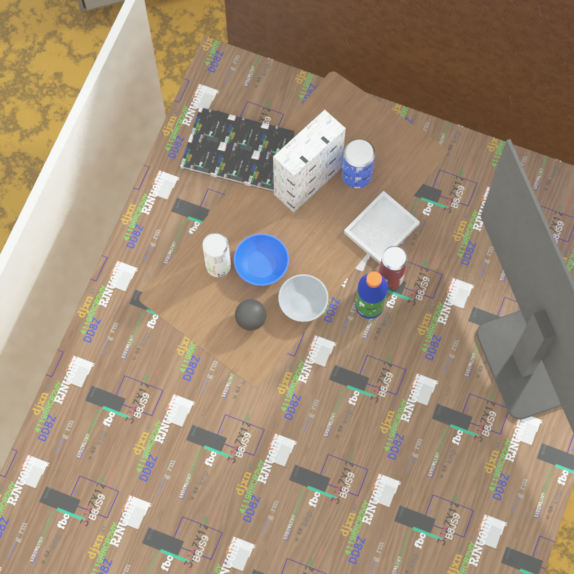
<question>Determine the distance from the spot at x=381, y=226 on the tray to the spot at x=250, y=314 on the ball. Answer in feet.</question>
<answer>1.2 feet.</answer>
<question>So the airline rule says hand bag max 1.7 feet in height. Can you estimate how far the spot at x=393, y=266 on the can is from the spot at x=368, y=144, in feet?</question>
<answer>0.9 feet.</answer>
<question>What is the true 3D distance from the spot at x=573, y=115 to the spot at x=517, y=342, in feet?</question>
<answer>1.9 feet.</answer>
